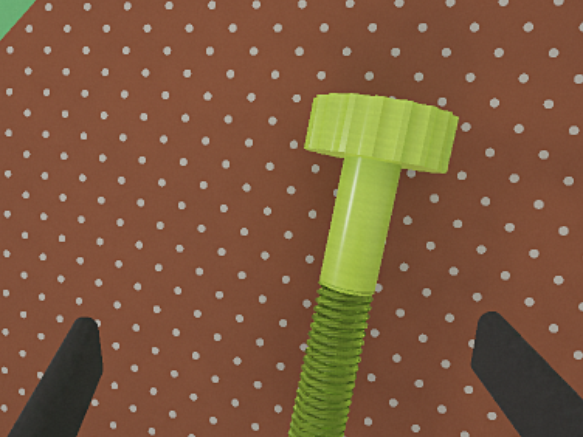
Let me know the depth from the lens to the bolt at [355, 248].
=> 16.3 cm
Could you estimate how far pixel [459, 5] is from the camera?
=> 18.6 cm
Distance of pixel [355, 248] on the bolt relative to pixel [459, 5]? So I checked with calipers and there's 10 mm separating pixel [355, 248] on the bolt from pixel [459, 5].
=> I think there's been a mix-up: it looks like 10.1 cm, not 10 mm.
